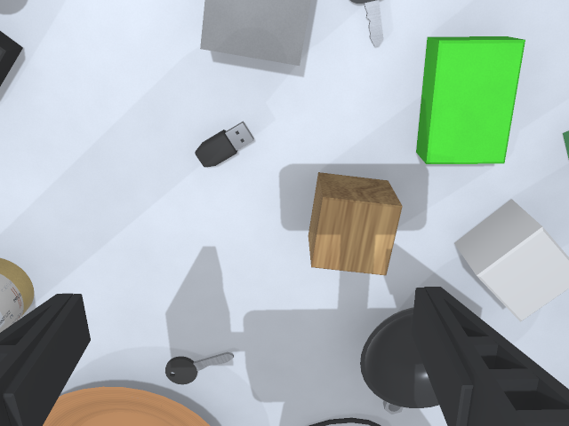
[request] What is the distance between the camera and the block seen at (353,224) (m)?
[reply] 0.272 m
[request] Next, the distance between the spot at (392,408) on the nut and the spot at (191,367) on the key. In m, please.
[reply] 0.149 m
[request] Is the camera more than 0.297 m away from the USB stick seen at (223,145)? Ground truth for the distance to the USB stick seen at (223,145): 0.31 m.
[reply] yep
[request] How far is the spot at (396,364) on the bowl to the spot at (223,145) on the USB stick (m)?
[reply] 0.211 m
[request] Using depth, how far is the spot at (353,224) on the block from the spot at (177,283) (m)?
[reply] 0.141 m
